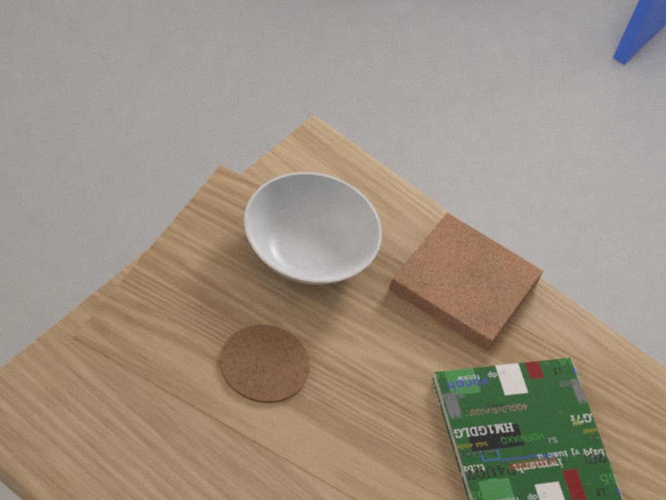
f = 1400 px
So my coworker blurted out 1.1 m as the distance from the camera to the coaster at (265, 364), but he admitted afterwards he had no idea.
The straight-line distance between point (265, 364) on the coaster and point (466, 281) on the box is 0.25 m.
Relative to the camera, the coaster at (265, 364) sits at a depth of 1.49 m.
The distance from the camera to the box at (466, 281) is 1.57 m.
